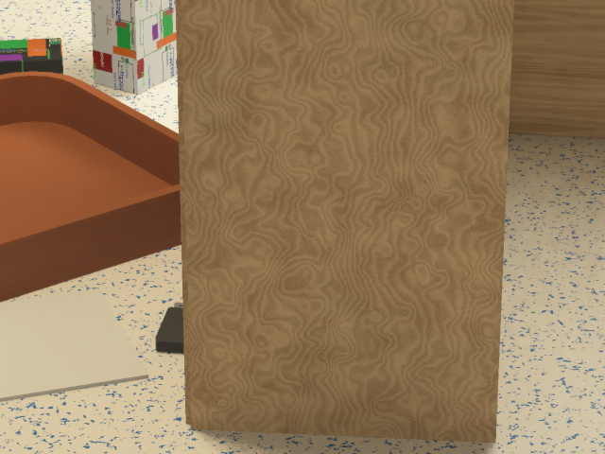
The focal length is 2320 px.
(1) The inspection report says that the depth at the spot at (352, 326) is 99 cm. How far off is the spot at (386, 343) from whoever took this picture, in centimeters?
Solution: 99 cm
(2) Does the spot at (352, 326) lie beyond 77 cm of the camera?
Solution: Yes
